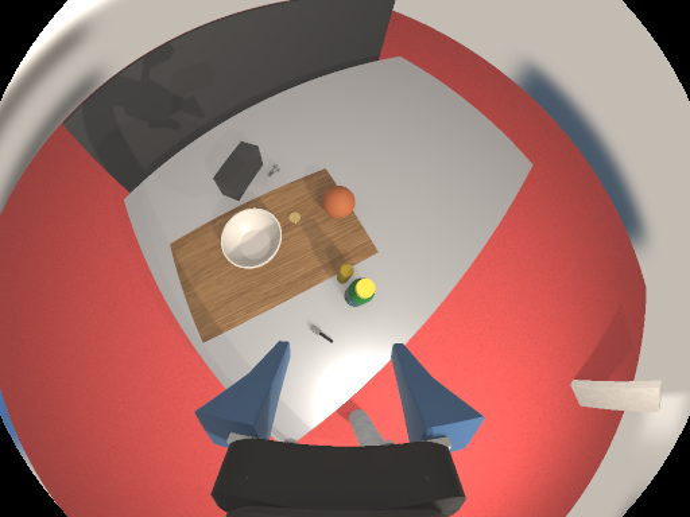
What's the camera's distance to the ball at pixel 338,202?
436 millimetres
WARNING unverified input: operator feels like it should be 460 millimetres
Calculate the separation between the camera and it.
436 millimetres
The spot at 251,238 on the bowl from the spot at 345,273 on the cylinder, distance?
211 millimetres
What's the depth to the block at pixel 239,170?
425 millimetres
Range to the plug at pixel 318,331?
415 millimetres
